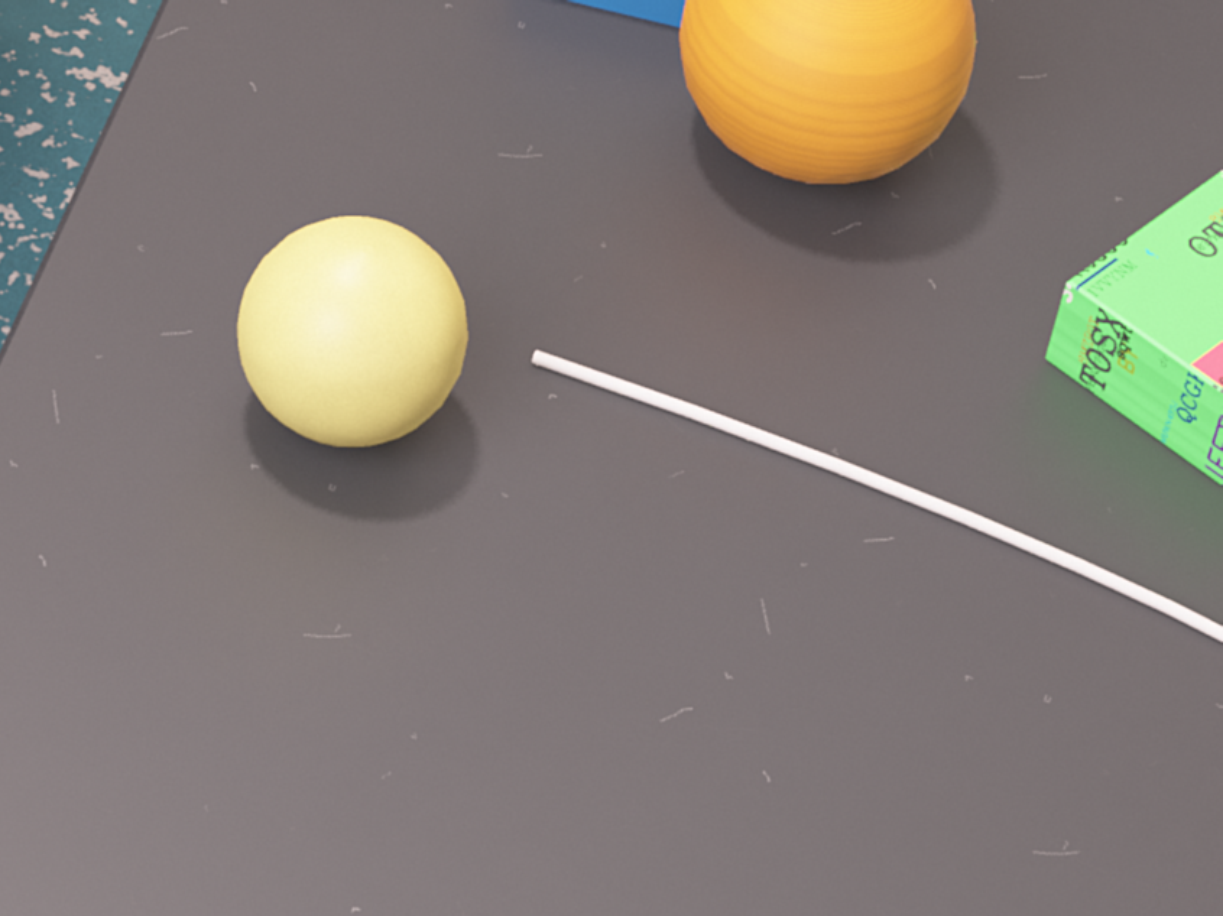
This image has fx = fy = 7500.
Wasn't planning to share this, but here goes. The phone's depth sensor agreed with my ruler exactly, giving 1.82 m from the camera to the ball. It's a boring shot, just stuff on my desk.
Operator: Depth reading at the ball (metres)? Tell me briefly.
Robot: You said it's 1.82 m.
